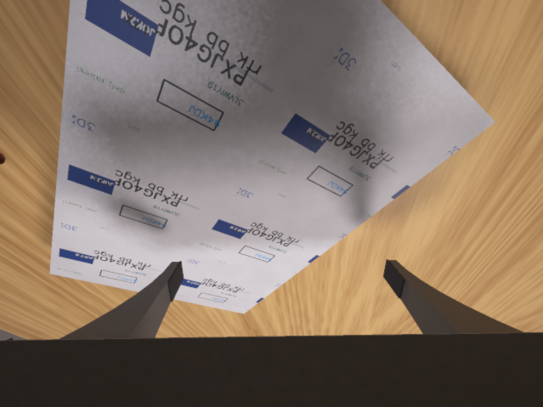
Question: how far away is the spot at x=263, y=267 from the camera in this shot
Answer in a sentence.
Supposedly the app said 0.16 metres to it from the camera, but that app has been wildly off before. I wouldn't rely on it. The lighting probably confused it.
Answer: In camera coordinates, the spot at x=263, y=267 has a depth of 0.167 metres.

